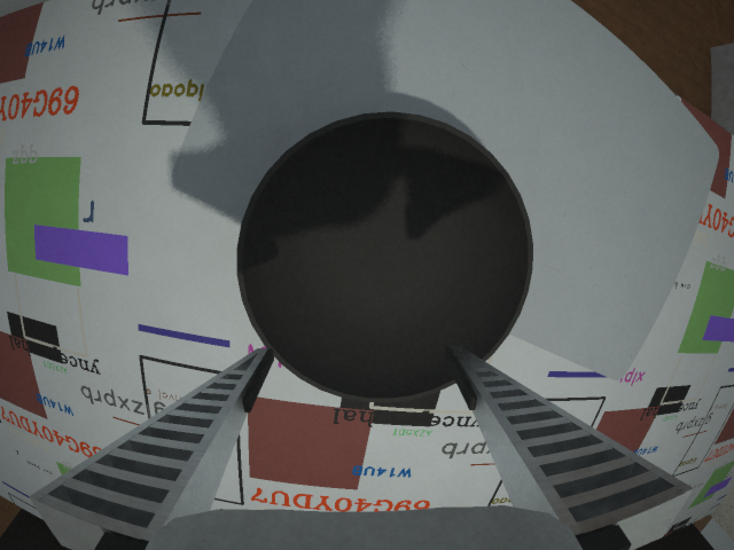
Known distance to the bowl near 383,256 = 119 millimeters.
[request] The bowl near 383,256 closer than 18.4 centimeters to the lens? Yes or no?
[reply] Yes
